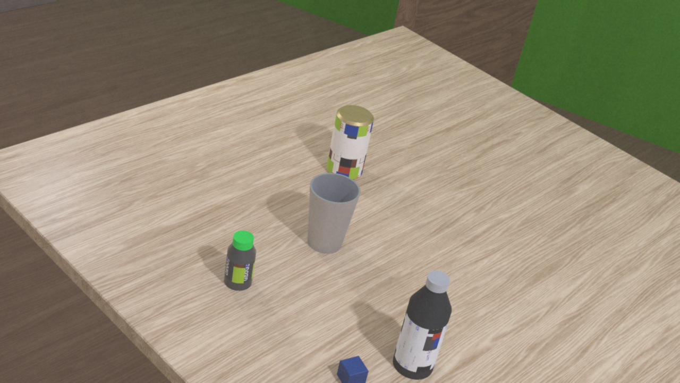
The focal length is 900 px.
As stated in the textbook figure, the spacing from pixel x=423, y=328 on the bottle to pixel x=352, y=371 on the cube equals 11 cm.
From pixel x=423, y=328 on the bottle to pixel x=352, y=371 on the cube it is 11 cm.
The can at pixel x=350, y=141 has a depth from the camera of 154.1 cm.
